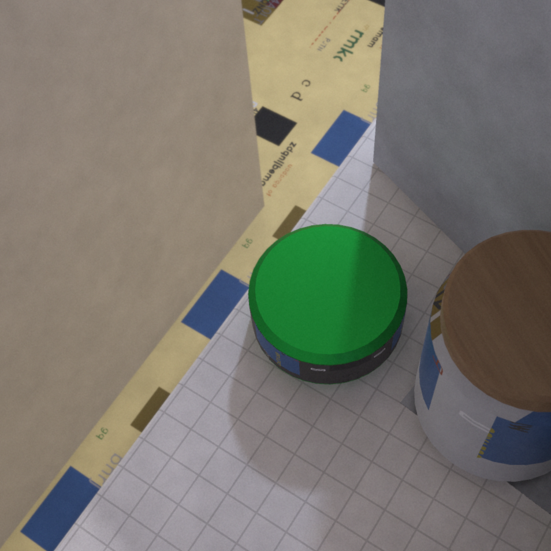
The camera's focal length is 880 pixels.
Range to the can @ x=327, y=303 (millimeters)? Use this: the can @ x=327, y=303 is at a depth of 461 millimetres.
Measured from the camera, the can @ x=327, y=303 is 461 millimetres away.
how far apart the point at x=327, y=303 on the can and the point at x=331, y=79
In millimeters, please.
The direct distance between the point at x=327, y=303 on the can and the point at x=331, y=79 works out to 1006 millimetres.
